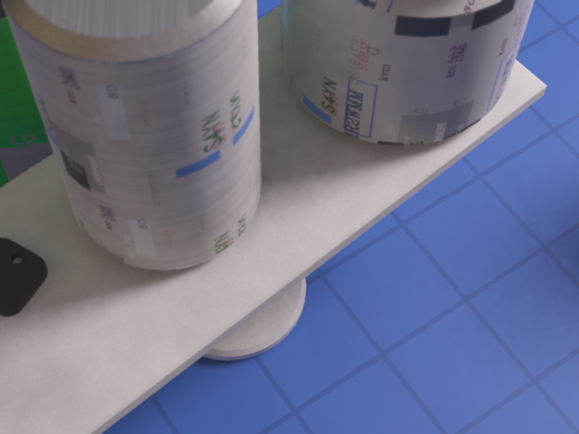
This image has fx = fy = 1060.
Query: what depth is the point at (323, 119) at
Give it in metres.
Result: 0.38
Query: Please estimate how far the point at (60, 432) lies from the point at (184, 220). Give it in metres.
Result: 0.077
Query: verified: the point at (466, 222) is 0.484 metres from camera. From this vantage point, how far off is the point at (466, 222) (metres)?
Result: 0.484
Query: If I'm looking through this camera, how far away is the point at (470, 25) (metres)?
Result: 0.327
